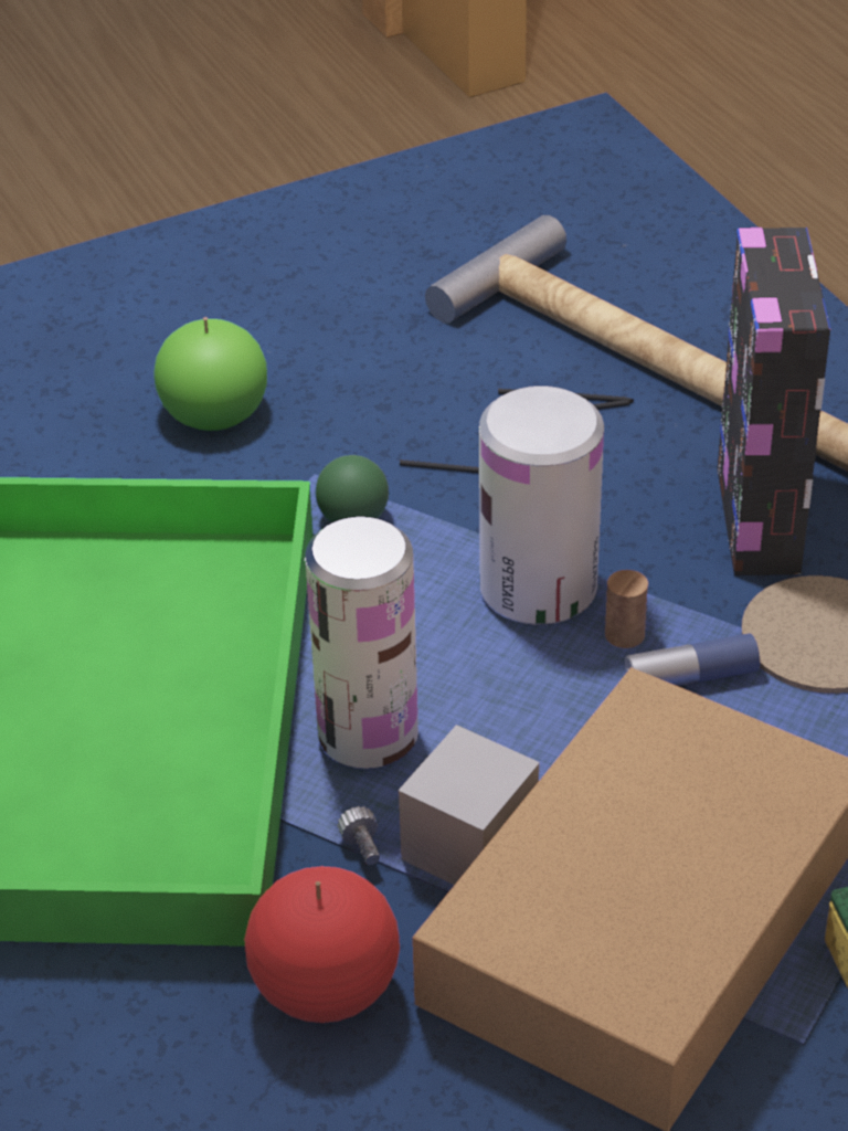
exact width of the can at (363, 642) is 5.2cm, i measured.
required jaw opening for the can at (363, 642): 5.2cm
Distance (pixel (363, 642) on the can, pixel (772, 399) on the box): 26.5cm
